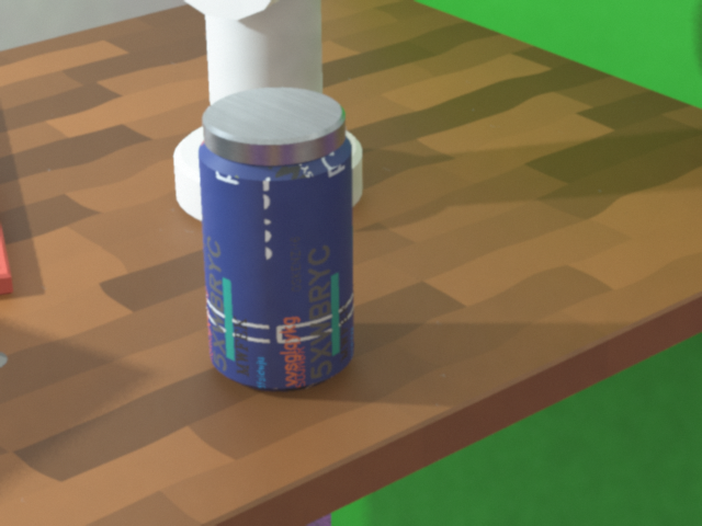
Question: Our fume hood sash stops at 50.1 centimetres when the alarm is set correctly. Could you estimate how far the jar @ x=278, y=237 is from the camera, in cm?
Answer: Somewhere near 80.7 centimetres.

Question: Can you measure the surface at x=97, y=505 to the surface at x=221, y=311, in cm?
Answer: approx 12.9 centimetres

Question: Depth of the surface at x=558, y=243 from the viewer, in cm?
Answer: The depth is 100.7 centimetres.

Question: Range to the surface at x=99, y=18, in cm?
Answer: I'd estimate 164.3 centimetres.

